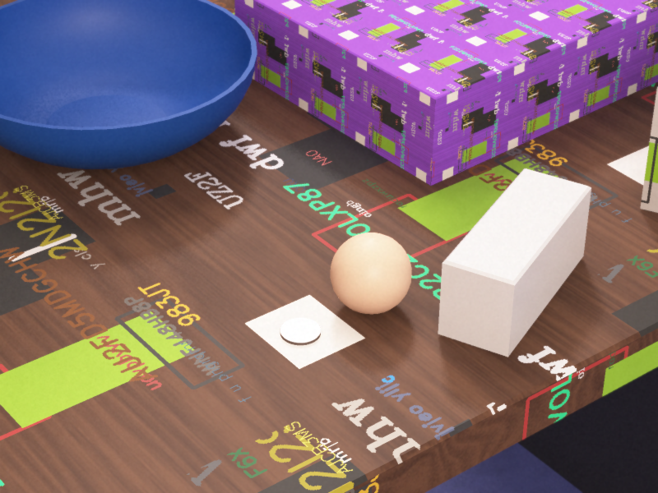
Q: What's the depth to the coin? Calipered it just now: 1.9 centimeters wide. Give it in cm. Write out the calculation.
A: Actual size = 1.9 cm (as stated)
Edges: (280, 331), (320, 331)
Apparent size = 320 − 280 = 40 px
Focal length ≈ 1620 px
Distance = focal length × actual size / apparent size = 1620 × 1.9 / 40 = 77.0 cm
